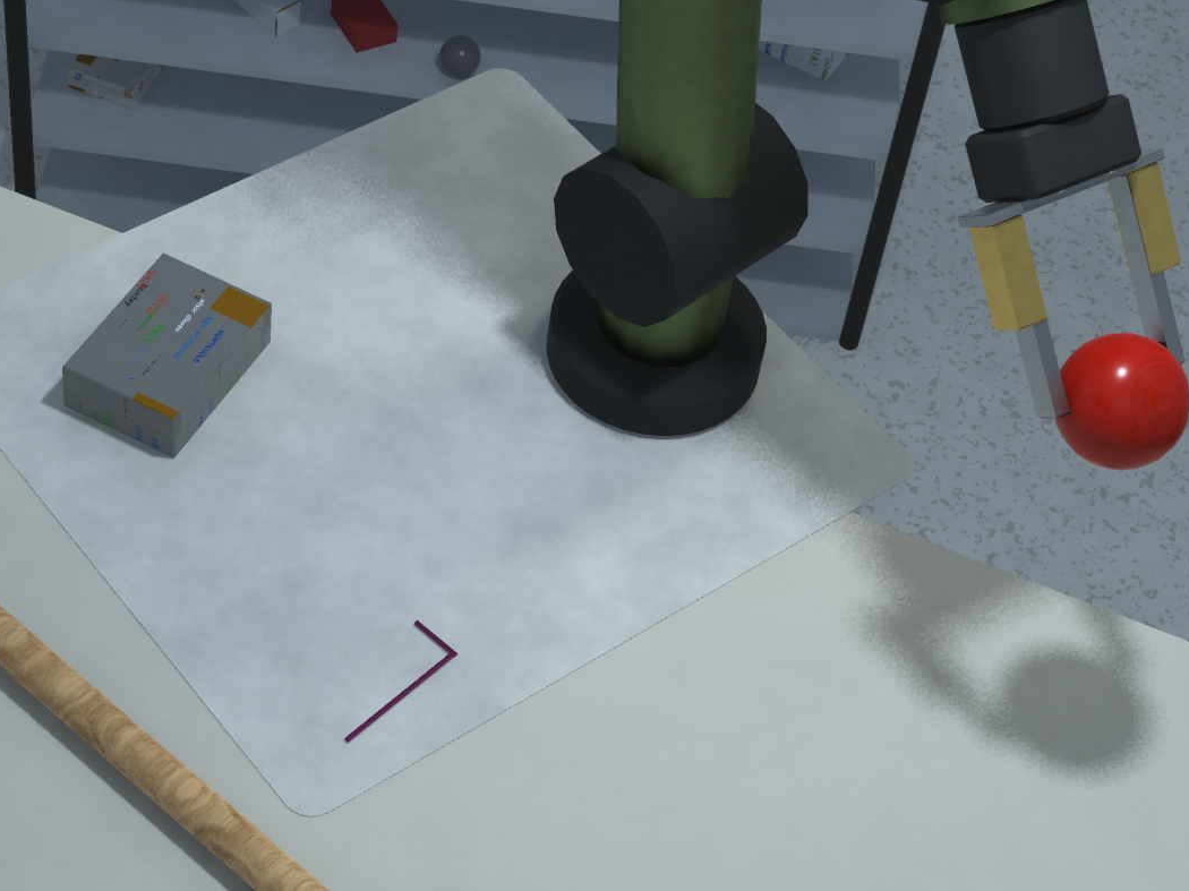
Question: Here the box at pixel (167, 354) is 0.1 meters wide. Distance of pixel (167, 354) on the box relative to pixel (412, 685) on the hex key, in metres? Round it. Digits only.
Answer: 0.2

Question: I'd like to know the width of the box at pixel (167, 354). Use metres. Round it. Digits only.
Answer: 0.1

